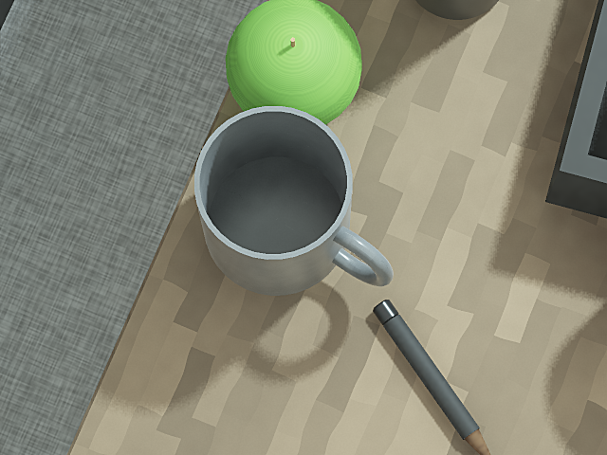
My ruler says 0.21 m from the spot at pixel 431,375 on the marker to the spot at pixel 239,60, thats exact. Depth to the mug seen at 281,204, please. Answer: 1.22 m
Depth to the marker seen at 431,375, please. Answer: 1.19 m
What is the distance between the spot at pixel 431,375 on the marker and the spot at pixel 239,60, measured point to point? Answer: 0.21 m
